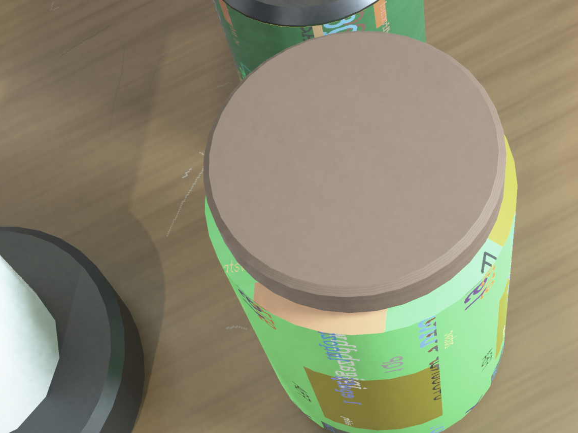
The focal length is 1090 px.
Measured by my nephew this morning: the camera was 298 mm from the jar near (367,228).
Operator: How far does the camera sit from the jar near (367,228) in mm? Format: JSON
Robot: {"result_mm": 298}
